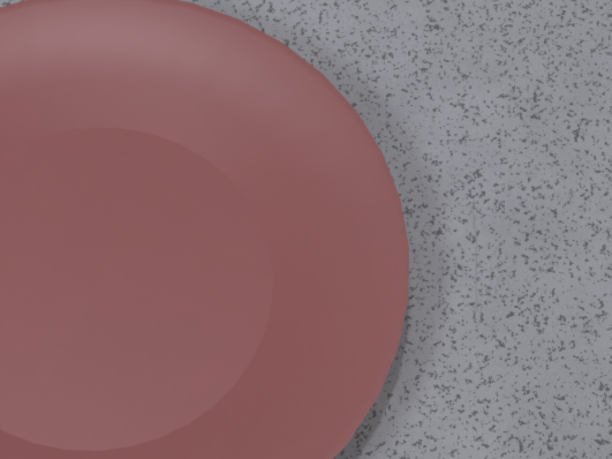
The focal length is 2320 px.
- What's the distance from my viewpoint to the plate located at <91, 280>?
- 0.726 m
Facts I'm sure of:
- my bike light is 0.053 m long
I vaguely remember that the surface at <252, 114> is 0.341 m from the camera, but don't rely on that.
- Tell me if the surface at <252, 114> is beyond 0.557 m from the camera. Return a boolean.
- True
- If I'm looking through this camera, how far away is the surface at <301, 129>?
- 0.738 m
